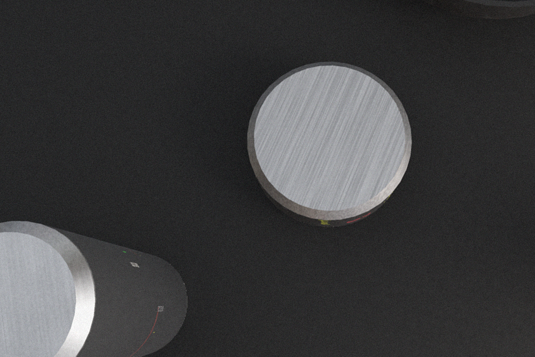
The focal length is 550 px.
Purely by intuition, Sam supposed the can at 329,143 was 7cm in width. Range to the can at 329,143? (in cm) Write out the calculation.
Actual size ≈ 8.4 cm
Endpoints: (263, 93), (392, 192)
Size in pixels = √((392 − 263)² + (192 − 93)²) = 163 px
Distance from the camera = focal length × actual size / size in pixels = 550 × 8.4 / 163 = 28.3 cm
